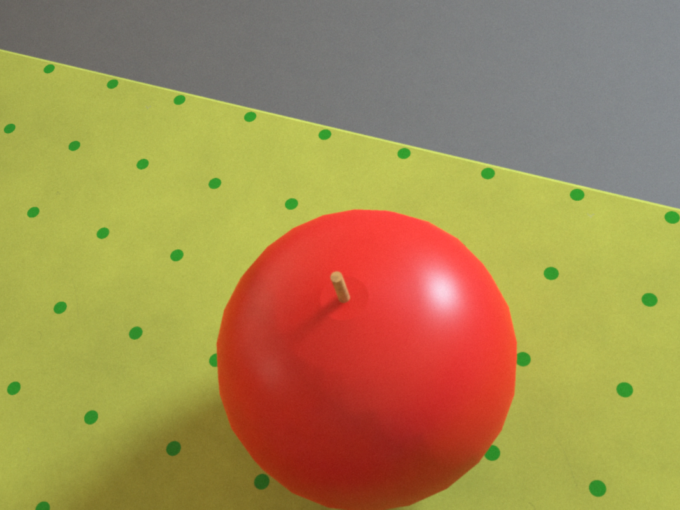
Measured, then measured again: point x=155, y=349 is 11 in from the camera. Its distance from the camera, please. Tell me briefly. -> No need to estimate: it's 11 in.
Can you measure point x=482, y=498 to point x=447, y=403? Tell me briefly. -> I get 2 in.
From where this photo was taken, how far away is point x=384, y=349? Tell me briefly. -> 8 in.
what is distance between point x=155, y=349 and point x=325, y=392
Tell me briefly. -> I get 4 in.
